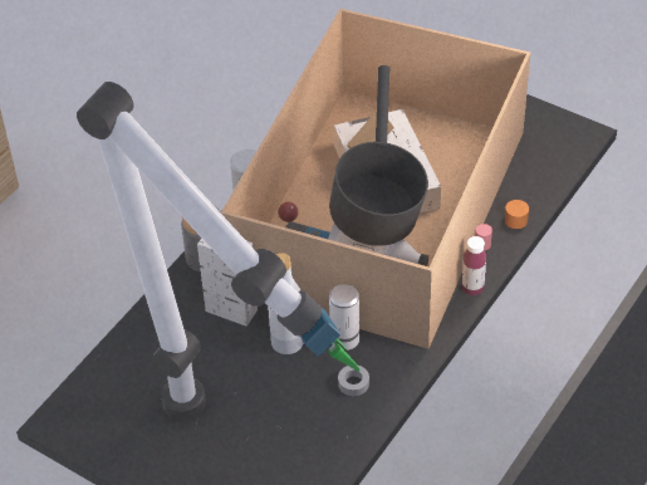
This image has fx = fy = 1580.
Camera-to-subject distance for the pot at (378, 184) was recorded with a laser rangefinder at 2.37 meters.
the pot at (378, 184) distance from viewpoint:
2.37 meters
